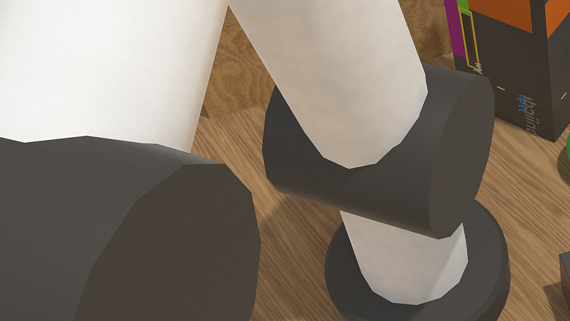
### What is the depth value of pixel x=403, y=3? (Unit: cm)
91.4

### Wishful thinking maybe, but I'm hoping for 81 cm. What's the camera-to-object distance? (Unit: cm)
91.4

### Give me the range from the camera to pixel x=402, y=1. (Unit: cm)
91.1

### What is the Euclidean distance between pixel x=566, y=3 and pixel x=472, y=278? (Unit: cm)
21.1

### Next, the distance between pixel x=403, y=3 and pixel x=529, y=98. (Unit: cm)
13.6

